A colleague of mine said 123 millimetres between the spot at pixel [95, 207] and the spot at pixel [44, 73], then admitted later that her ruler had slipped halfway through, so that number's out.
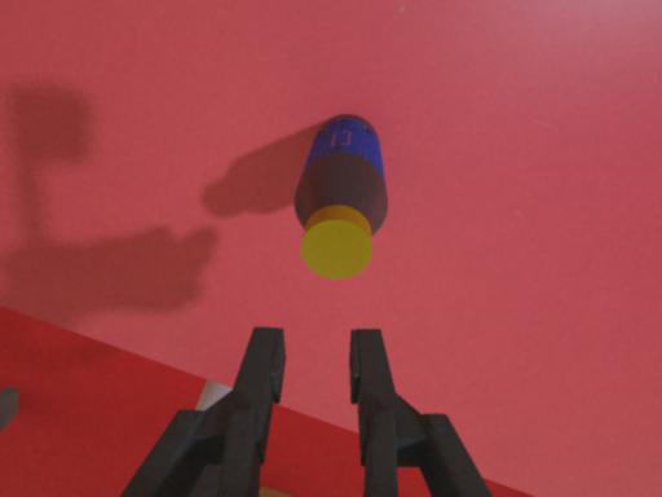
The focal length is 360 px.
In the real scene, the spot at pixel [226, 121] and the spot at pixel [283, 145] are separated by 43 millimetres, point to point.
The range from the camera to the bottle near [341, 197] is 161 millimetres.
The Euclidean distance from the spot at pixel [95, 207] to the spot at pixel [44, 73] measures 104 millimetres.
